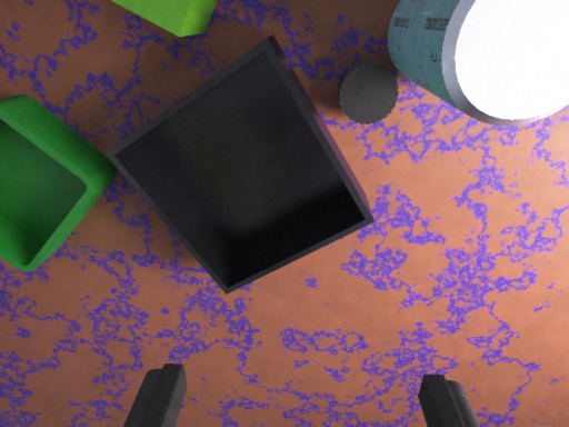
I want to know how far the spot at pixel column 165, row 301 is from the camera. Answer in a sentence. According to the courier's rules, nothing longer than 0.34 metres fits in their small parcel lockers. The spot at pixel column 165, row 301 has a depth from the camera of 0.375 metres.
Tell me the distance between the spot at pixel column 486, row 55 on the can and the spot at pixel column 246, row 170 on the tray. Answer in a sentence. Between the spot at pixel column 486, row 55 on the can and the spot at pixel column 246, row 170 on the tray, the distance is 0.192 metres.
